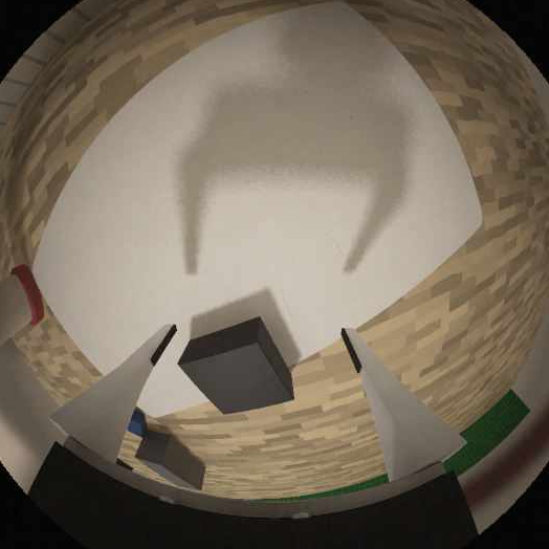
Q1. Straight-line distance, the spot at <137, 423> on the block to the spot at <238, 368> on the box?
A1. 9.1 in

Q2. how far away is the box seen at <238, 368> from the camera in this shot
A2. 5.2 in

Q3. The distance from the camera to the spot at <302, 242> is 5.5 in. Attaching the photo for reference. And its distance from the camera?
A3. 5.5 in

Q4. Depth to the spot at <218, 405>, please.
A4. 5.9 in

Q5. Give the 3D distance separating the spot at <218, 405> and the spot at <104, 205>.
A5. 7.7 in

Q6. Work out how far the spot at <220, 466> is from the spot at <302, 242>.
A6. 17.3 in

